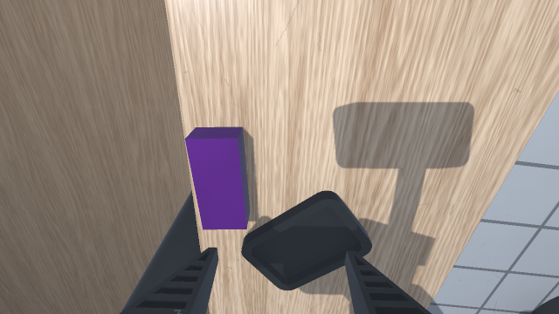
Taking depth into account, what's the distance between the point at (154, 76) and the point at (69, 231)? 91.9 centimetres
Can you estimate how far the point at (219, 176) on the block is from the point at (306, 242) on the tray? 9.7 centimetres
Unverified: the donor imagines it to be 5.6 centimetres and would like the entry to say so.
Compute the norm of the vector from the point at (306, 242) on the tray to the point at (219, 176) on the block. 9.7 centimetres
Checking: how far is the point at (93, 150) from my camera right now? 103.4 centimetres
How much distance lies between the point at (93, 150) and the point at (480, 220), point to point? 123.7 centimetres
